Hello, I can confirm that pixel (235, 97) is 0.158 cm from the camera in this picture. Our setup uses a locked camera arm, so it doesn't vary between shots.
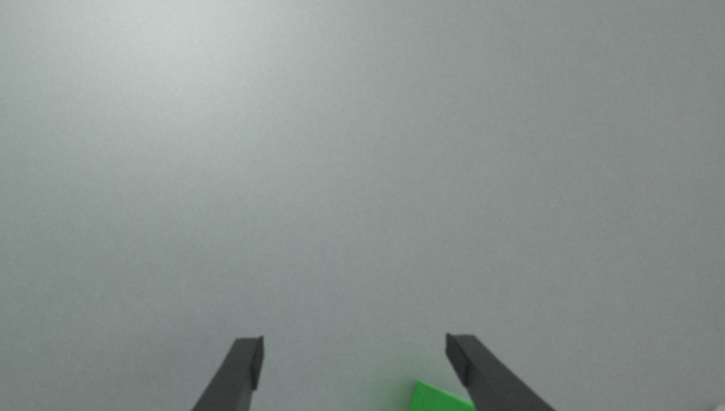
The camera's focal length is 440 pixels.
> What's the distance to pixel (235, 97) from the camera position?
It looks closer to 0.158 meters, so I'd double-check that 0.158 cm.
